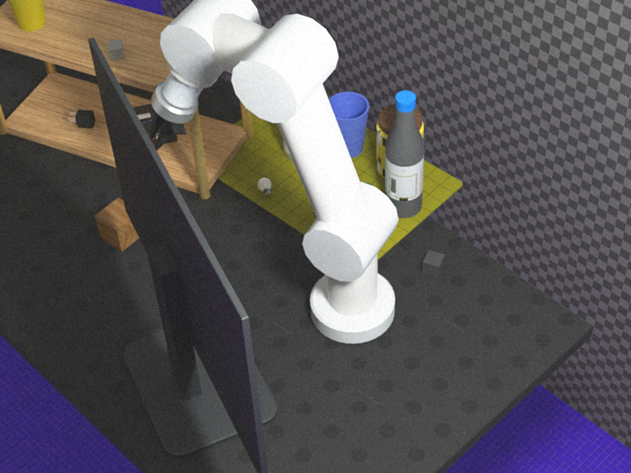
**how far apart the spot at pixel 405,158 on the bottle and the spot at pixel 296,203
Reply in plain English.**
Straight-line distance, the spot at pixel 405,158 on the bottle to the spot at pixel 296,203: 0.22 m.

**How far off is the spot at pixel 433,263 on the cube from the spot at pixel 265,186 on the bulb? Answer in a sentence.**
The Euclidean distance from the spot at pixel 265,186 on the bulb to the spot at pixel 433,263 on the cube measures 0.32 m.

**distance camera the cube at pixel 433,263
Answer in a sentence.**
The camera sees the cube at pixel 433,263 at a depth of 1.87 m.

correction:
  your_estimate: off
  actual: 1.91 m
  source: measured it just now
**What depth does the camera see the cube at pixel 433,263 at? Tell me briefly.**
The depth of the cube at pixel 433,263 is 1.91 m.

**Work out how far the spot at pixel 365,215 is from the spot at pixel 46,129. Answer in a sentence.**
A straight line from the spot at pixel 365,215 to the spot at pixel 46,129 would be 0.74 m long.

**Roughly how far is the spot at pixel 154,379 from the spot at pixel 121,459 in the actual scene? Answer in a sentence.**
As the crow flies, the spot at pixel 154,379 to the spot at pixel 121,459 is 0.92 m.

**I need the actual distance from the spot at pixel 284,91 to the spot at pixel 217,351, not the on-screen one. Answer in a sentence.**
Measured in 3D, the distance from the spot at pixel 284,91 to the spot at pixel 217,351 is 0.34 m.

